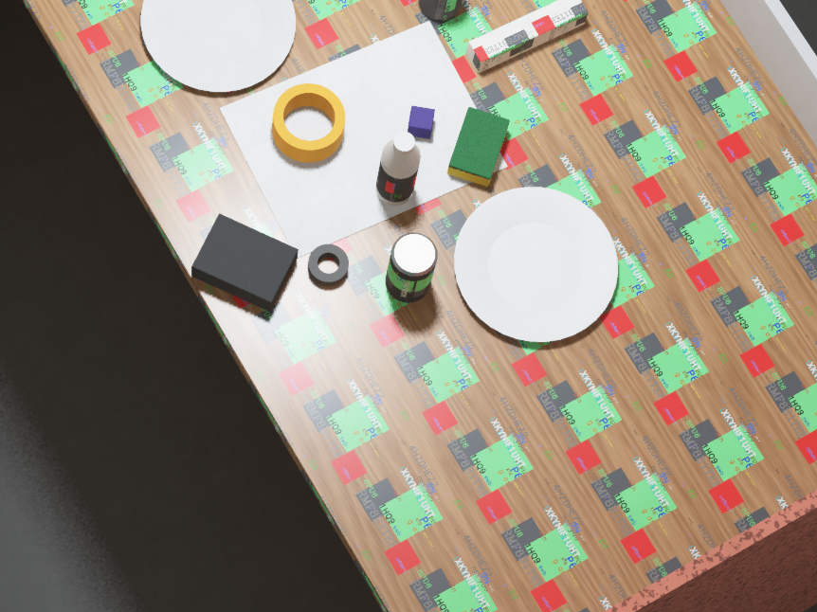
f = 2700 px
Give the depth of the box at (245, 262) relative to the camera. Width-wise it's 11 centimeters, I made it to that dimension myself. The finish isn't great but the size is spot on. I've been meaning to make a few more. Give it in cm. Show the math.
True size ≈ 11.0 cm (given)
Endpoints: (203, 243), (286, 281)
Size in pixels = √((286 - 203)² + (281 - 243)²) = 91 px
Distance = focal length × true size / size in pixels = 2700 × 11.0 / 91 = 326.4 cm
